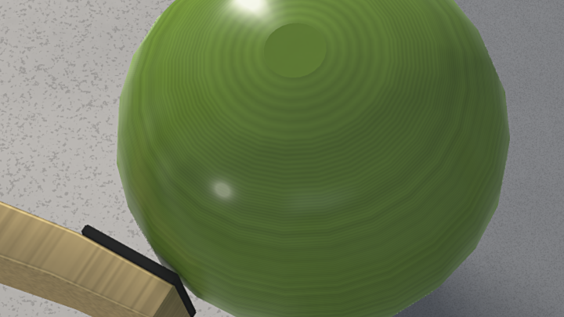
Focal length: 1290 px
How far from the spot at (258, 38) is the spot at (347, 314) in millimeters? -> ~49 mm
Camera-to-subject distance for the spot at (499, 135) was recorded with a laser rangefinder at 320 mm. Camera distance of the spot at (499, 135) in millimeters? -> 320 mm
